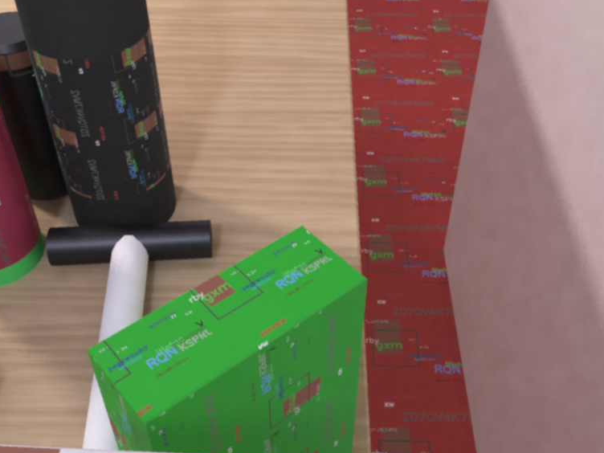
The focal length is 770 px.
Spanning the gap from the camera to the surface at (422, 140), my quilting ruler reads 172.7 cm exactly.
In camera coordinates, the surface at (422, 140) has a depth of 172.7 cm.
